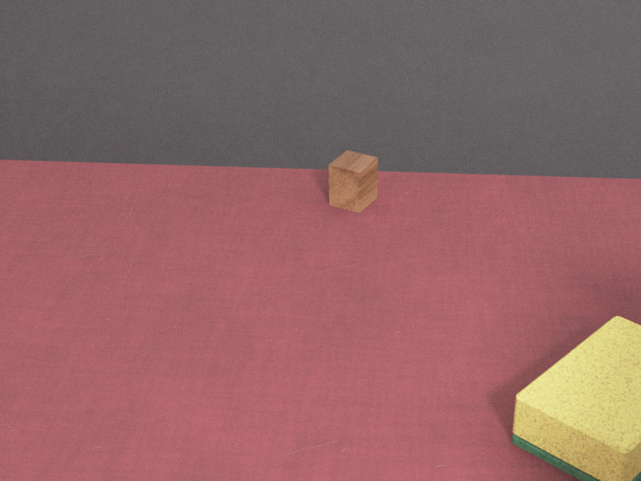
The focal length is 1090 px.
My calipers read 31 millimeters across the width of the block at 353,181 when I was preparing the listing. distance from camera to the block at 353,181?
670 millimeters
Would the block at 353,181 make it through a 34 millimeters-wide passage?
yes
